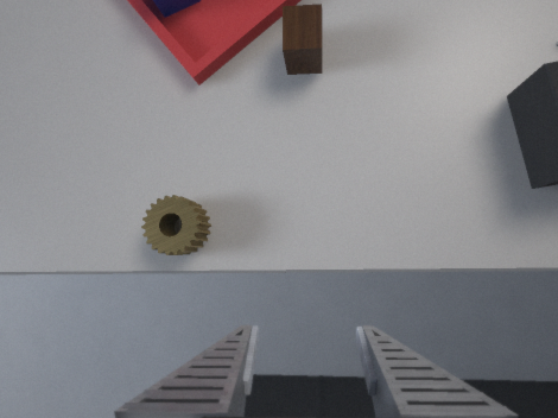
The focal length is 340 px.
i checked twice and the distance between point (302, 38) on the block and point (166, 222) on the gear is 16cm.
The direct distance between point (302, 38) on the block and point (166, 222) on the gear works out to 16cm.
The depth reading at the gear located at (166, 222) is 25cm.
